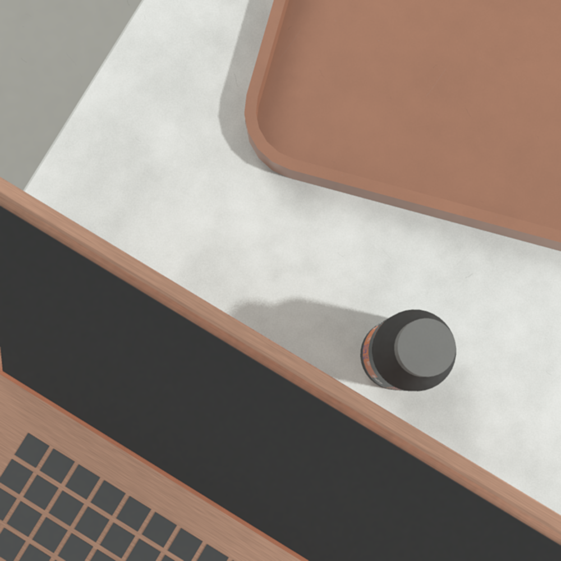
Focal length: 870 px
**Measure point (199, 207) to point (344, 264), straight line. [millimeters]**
Around 104 millimetres.

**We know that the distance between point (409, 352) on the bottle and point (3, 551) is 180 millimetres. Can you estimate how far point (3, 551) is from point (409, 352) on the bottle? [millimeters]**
180 millimetres.

